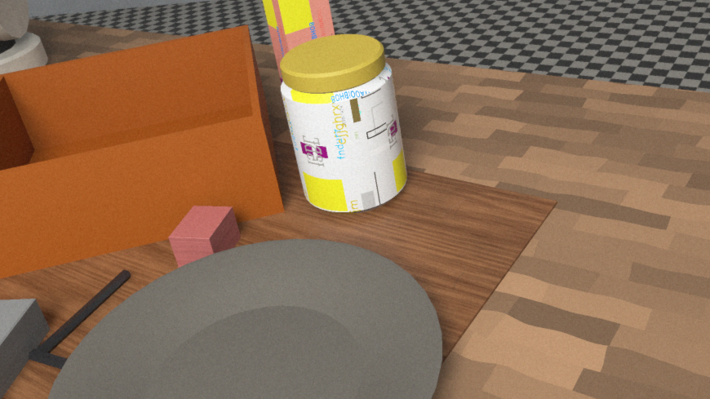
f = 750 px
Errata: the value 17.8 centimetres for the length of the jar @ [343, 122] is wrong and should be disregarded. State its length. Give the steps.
Distance from the camera: about 54.8 cm
Opposite edges: (327, 36), (362, 211)
Span in the image = sqrt((362 - 327)^2 + (211 - 36)^2) = 178 px
Physical span = distance from the camera * span in the image / focal length = 54.8 * 178 / 750 = 13.0 cm
